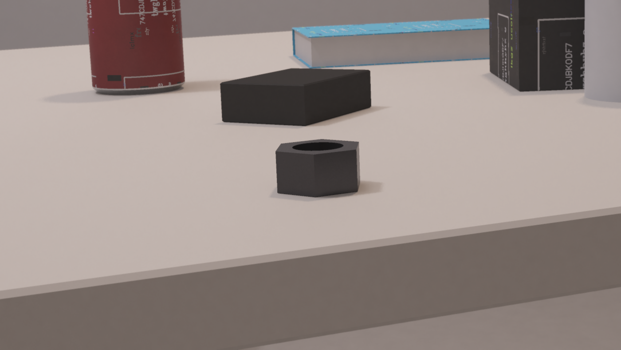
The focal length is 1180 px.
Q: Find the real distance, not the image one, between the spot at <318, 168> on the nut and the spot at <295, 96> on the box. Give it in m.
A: 0.19
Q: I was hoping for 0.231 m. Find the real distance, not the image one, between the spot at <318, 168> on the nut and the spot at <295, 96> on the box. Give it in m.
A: 0.19
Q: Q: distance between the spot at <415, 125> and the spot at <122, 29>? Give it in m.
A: 0.265
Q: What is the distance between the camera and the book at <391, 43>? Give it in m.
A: 0.956
